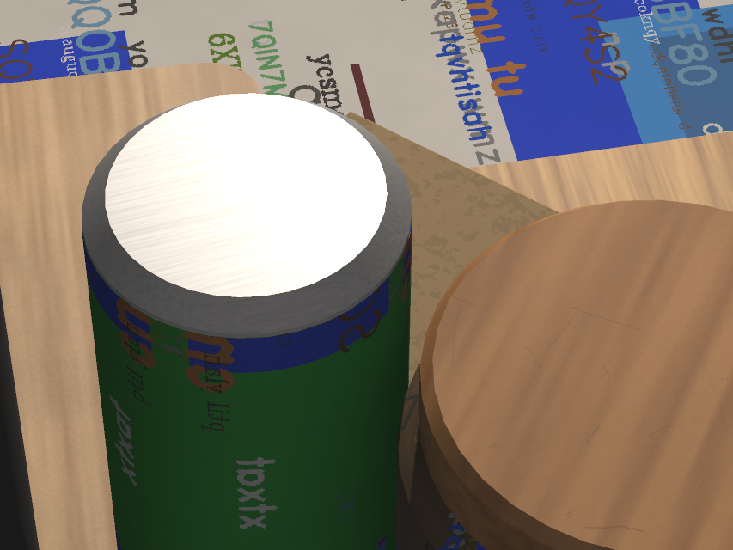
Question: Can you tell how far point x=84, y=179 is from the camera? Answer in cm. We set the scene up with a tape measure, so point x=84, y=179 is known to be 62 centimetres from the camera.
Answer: The depth is 62 centimetres.

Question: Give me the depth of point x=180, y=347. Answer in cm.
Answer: 42.2 centimetres.

